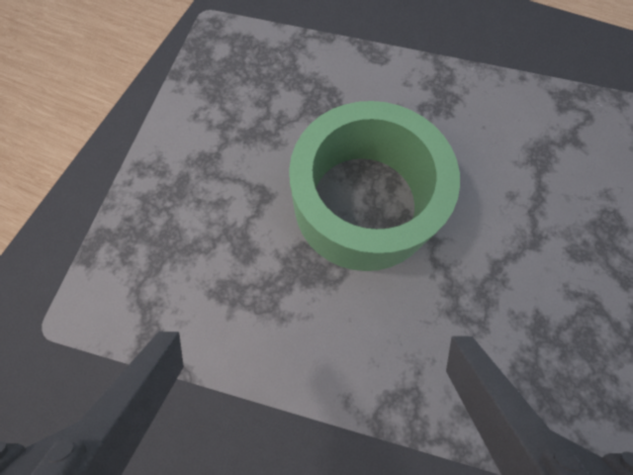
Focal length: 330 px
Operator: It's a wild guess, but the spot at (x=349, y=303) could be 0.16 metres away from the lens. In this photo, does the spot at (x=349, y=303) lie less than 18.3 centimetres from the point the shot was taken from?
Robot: Nope.
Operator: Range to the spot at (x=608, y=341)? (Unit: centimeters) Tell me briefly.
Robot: The spot at (x=608, y=341) sits about 21.5 centimetres away.
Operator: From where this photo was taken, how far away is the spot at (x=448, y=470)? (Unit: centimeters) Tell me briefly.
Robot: Maybe 19.4 centimetres.
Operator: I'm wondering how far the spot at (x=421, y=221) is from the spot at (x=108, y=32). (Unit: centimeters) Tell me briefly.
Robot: roughly 150.7 centimetres
